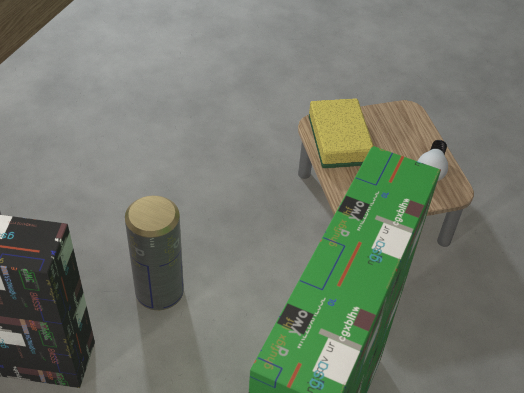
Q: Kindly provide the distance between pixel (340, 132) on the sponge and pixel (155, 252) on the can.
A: Around 25.7 centimeters
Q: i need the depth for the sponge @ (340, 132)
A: Around 85.1 centimeters
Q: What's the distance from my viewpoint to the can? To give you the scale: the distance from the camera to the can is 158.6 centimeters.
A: 158.6 centimeters
